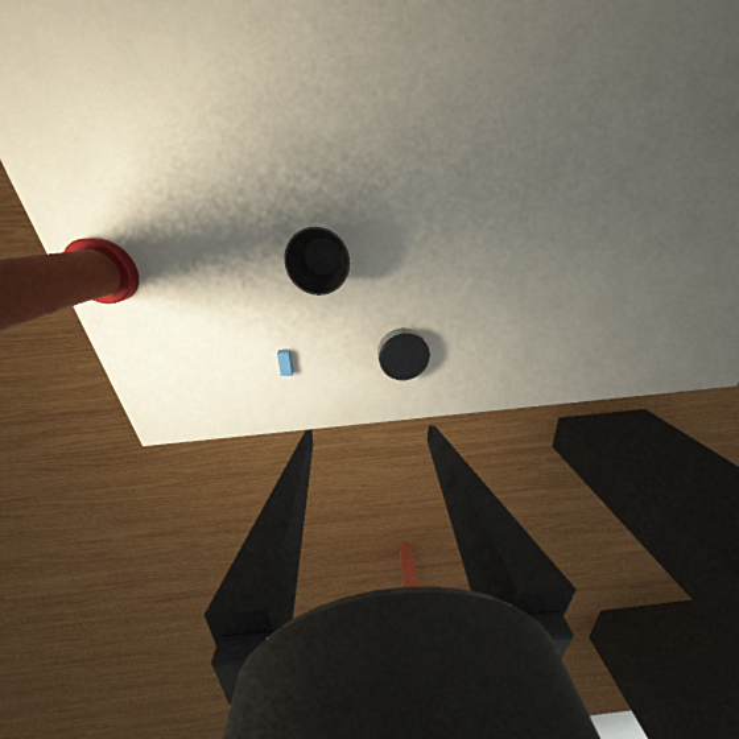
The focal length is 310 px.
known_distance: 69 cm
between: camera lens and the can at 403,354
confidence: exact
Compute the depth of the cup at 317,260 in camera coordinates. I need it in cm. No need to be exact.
64 cm
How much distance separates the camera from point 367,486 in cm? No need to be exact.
214 cm
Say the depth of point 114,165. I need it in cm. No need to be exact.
55 cm
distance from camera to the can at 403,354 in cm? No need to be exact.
69 cm
